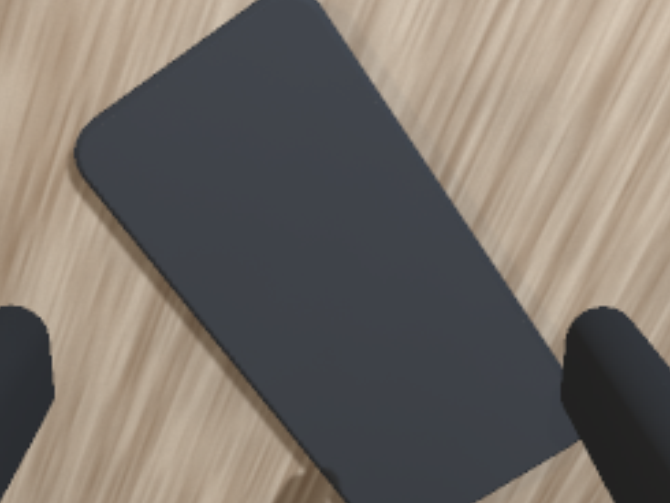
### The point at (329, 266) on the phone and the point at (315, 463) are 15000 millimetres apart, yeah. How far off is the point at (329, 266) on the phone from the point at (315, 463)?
15000 millimetres can't be right. It looks like about 58 millimetres.

